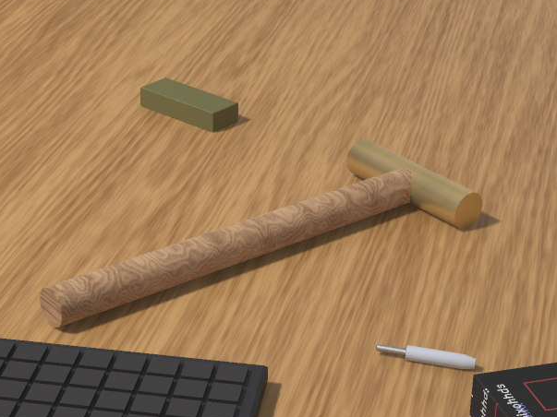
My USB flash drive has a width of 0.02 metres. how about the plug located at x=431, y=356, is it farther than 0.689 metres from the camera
yep
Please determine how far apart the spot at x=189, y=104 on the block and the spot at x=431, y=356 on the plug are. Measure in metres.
approx. 0.379 metres
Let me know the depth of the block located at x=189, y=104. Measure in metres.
approx. 1.163 metres
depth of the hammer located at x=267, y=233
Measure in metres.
approx. 0.964 metres
